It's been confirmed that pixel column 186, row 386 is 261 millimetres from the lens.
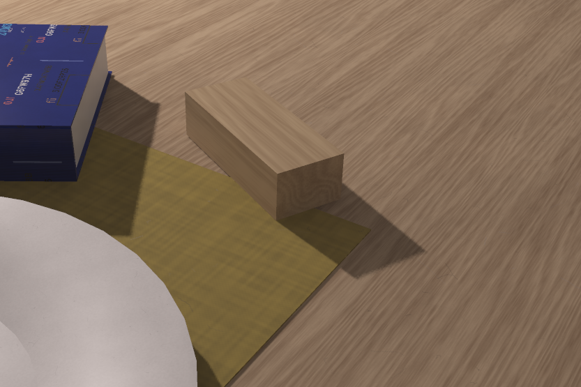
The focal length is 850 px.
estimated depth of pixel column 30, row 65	414 millimetres.
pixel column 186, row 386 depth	261 millimetres.
